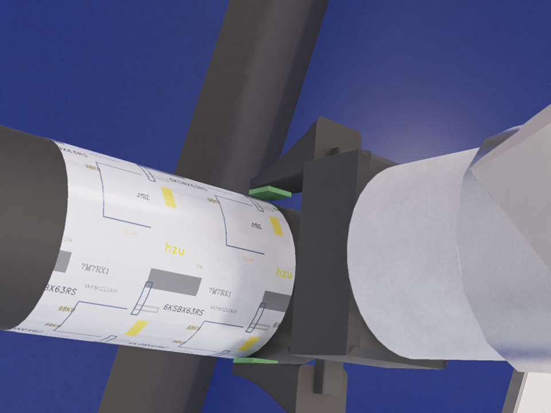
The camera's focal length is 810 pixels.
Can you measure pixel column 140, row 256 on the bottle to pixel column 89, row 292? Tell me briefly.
Around 2.3 cm, point to point.
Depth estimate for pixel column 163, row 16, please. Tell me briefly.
Depth: 152.6 cm.
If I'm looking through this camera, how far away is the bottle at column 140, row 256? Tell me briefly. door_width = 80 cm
That's 30.4 cm.
